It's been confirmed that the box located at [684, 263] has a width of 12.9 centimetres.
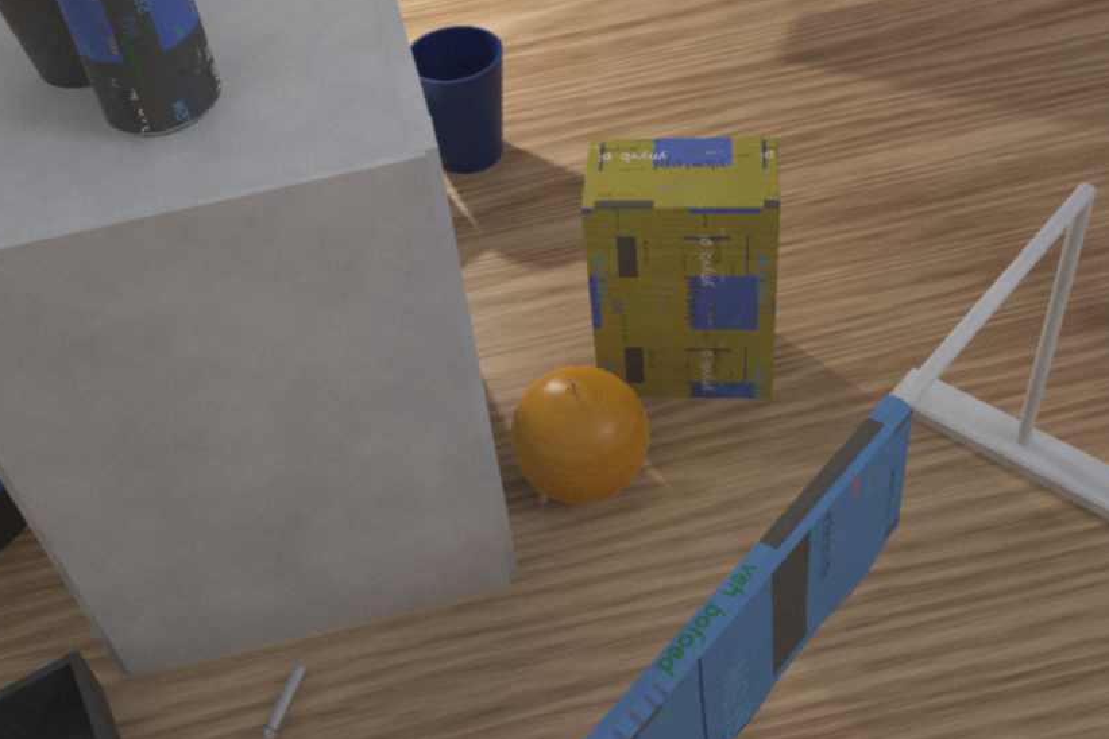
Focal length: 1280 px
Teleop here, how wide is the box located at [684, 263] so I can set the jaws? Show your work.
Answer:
Physical span = 12.9 cm (as stated)
There's nothing to calculate: the width is 12.9 cm.
